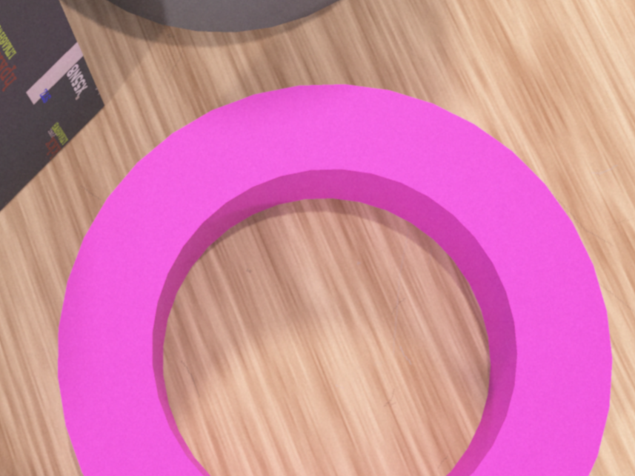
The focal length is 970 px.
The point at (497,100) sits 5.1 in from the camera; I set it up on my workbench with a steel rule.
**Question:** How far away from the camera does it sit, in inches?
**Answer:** 5.1

